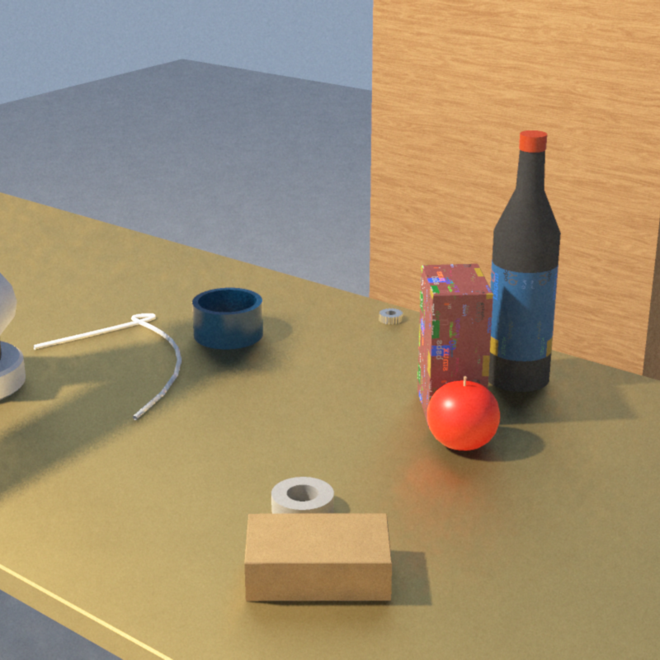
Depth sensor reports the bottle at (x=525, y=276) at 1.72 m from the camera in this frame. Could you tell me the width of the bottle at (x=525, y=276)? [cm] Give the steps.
Depth ≈ 172.0 cm (your figure)
Opposite edges: (491, 258), (558, 263)
Size in pixels = √((558 - 491)² + (263 - 258)²) = 67 px
Focal length ≈ 1260 px
Actual size = depth · size in pixels / focal length = 172.0 · 67 / 1260 = 9.1 cm
